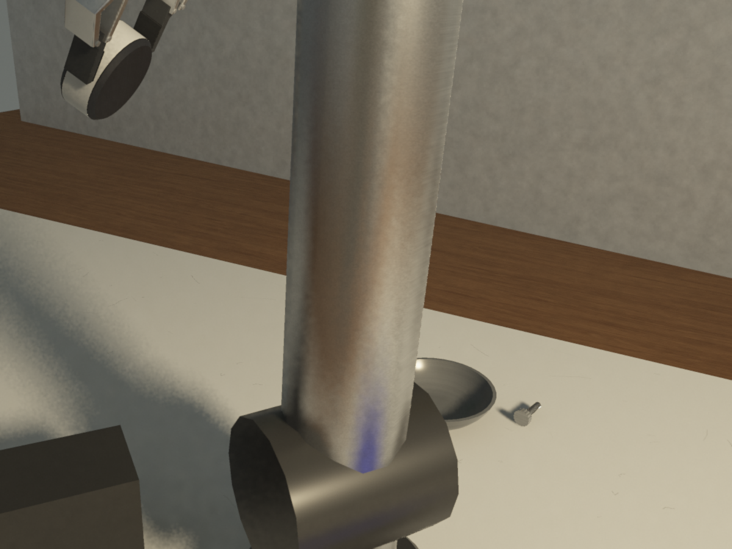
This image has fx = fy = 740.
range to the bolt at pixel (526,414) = 60 centimeters.
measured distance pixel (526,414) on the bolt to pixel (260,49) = 362 centimeters.
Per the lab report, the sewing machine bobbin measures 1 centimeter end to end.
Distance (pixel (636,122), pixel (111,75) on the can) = 283 centimeters.
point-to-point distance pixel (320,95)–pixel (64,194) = 366 centimeters.
